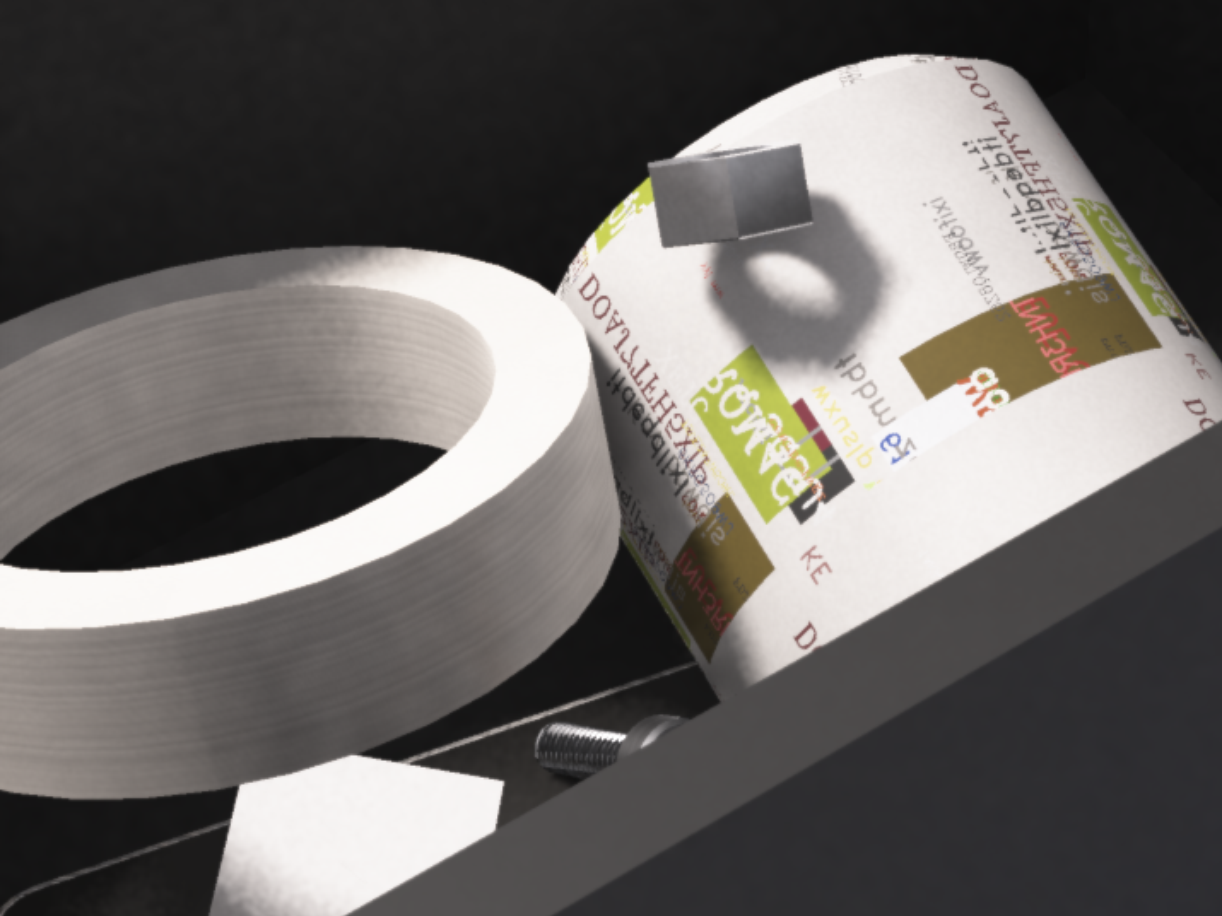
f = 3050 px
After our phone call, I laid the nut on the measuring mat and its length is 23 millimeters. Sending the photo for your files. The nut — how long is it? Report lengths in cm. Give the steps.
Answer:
Physical size ≈ 2.3 cm (from the question)
No estimate is needed, so the answer is 2.3 cm.
